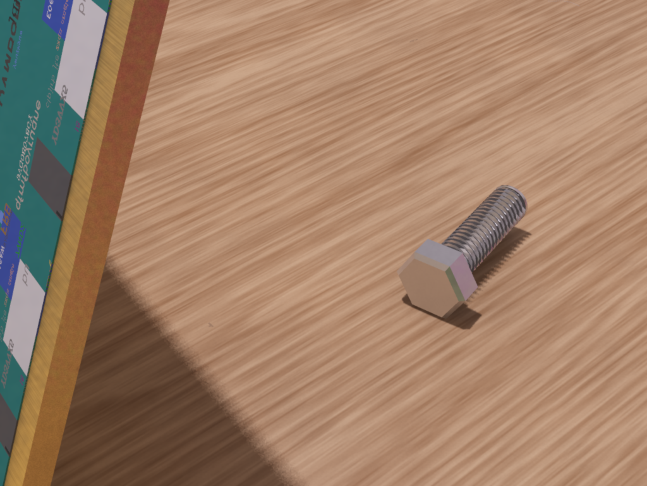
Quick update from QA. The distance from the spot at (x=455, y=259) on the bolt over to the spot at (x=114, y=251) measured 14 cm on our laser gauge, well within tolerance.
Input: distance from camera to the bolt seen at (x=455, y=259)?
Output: 36.8 cm
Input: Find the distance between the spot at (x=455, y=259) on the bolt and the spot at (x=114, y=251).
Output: 14 cm
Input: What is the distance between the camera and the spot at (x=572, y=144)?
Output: 47 cm
